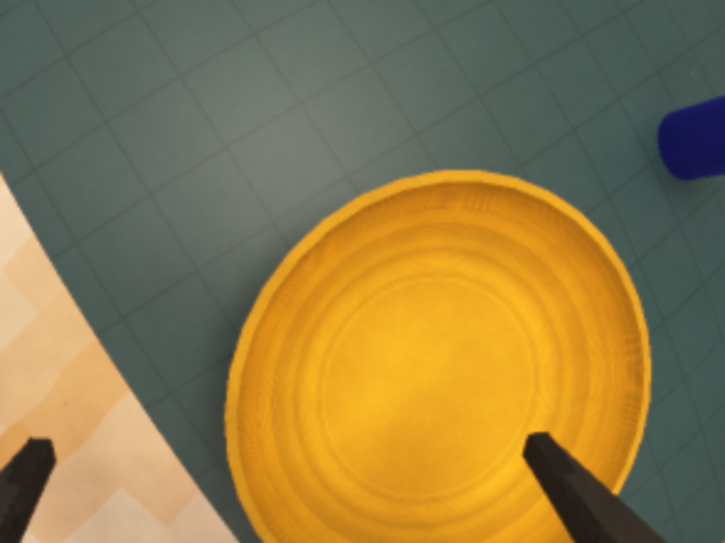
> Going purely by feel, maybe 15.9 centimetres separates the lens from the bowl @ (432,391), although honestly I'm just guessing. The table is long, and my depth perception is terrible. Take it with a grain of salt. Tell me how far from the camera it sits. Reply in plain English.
Relative to the camera, the bowl @ (432,391) sits at a depth of 18.9 centimetres.
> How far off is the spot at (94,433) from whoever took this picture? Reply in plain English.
The spot at (94,433) has a depth from the camera of 16.9 centimetres.
